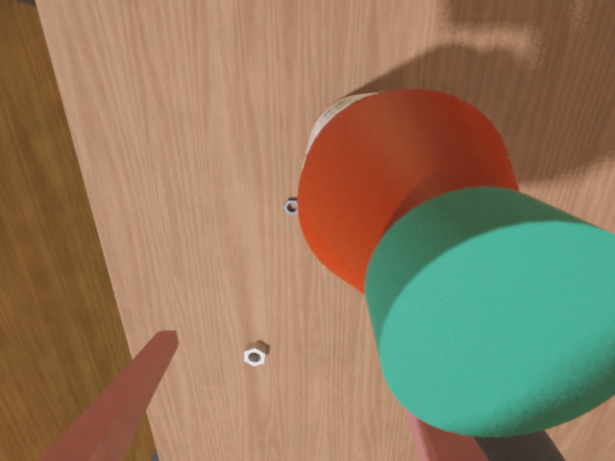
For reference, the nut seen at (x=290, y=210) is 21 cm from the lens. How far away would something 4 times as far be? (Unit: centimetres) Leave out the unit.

84

